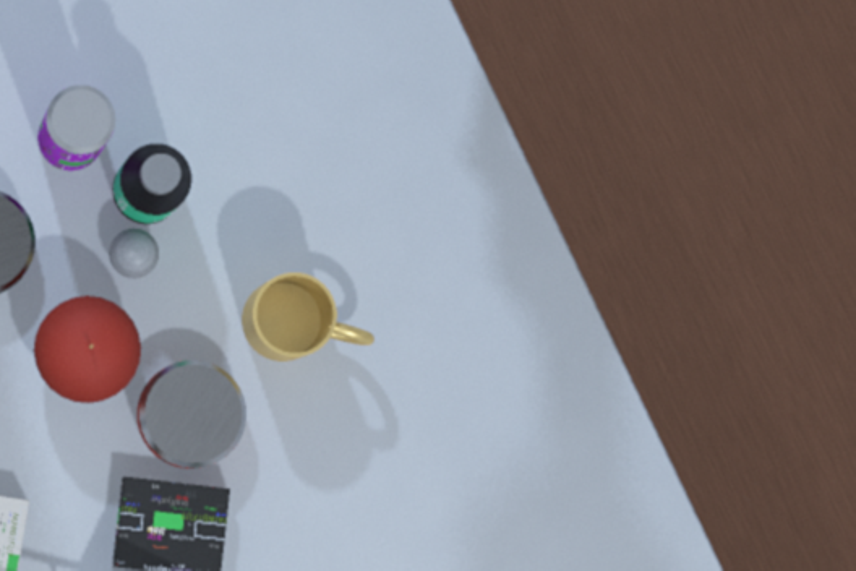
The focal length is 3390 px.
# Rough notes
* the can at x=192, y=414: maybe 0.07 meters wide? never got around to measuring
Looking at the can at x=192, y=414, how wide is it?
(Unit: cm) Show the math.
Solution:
Depth ≈ 266.7 cm
Opposite edges: (136, 414), (245, 414)
Size in pixels = 245 - 136 = 109 px
Real size = depth · size in pixels / focal length = 266.7 · 109 / 3390 = 8.6 cm
